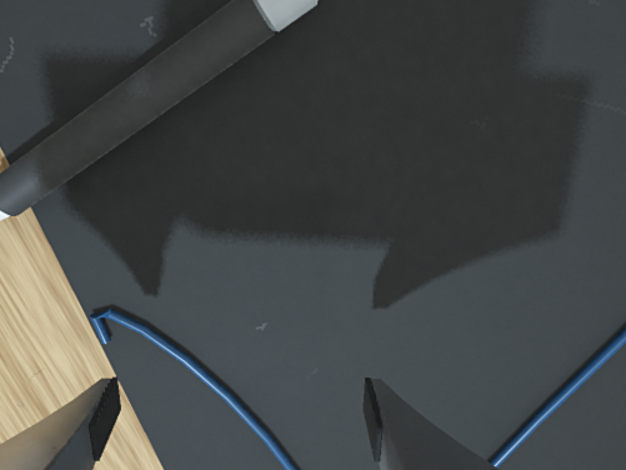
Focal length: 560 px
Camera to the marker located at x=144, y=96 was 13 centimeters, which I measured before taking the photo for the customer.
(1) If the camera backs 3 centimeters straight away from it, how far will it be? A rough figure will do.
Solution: 16 centimeters
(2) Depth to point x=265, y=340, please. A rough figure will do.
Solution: 17 centimeters
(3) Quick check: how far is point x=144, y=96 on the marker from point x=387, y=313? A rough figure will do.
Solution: 9 centimeters
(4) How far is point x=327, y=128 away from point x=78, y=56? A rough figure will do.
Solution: 7 centimeters
